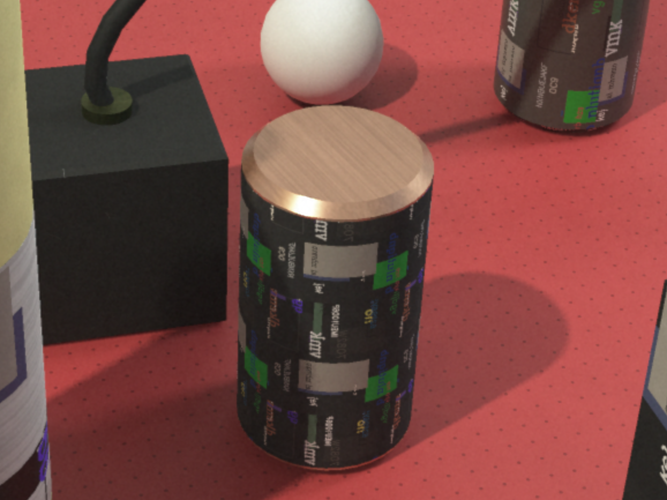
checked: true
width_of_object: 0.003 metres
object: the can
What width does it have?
I think there's been a mix-up: it looks like 0.064 metres, not 0.003 metres.

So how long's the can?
Around 0.133 metres

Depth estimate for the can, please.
Around 0.658 metres

